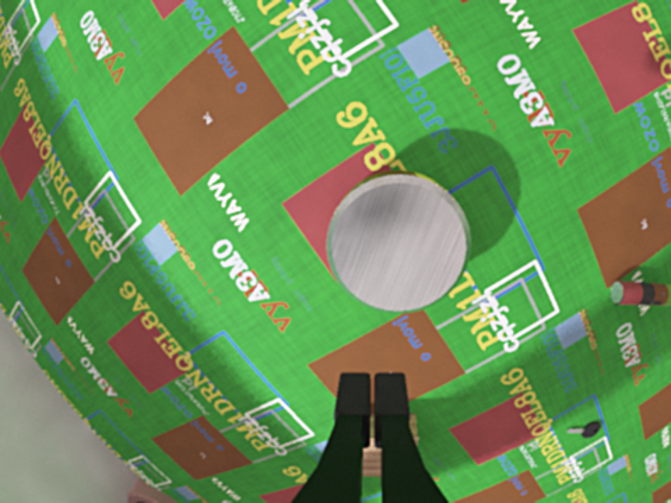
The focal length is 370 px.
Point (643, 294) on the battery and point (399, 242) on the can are 19.9 centimetres apart.
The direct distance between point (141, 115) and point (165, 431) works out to 30.7 centimetres.
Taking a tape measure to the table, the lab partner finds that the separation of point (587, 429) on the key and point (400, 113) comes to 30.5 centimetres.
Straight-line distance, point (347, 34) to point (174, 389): 30.1 centimetres.
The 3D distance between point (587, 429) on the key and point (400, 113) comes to 30.5 centimetres.
